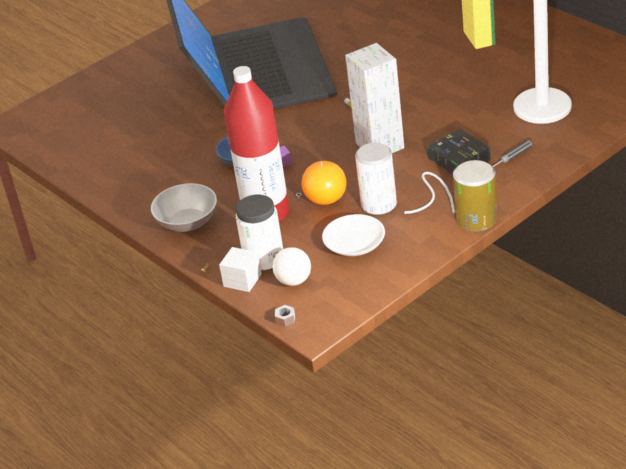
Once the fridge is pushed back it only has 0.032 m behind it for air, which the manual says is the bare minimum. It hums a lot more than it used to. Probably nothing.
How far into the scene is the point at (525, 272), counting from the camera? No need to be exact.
around 3.7 m

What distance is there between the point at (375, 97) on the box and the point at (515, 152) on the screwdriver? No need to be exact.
around 0.3 m

